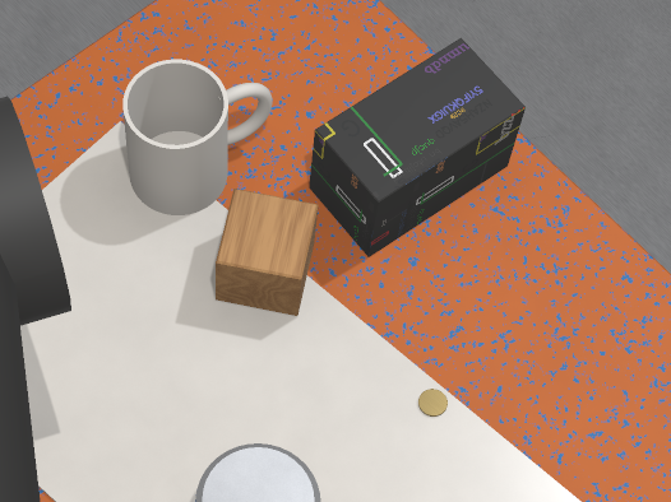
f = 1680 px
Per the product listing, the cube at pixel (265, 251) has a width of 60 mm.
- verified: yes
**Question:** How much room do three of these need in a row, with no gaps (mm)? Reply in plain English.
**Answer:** Going by the figure you gave, it's 180 mm.

